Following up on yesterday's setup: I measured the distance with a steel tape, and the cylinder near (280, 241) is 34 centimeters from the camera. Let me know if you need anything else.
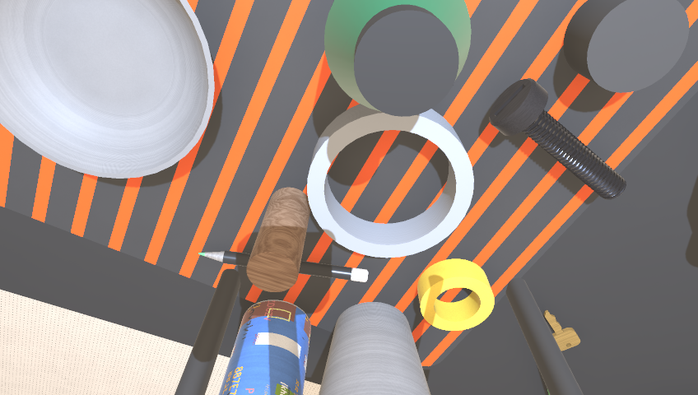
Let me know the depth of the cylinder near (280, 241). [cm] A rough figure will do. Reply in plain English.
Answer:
The range from the camera to the cylinder near (280, 241) is 34 centimeters.
